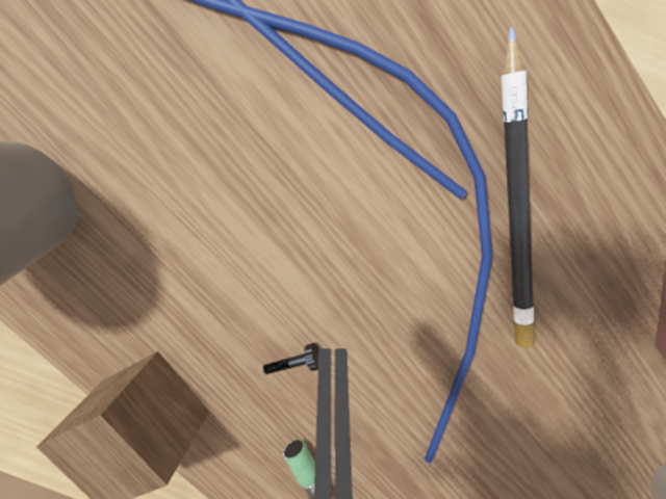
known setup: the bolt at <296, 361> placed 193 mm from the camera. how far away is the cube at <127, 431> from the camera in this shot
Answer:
about 179 mm
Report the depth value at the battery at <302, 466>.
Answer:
about 214 mm
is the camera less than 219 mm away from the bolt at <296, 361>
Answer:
yep
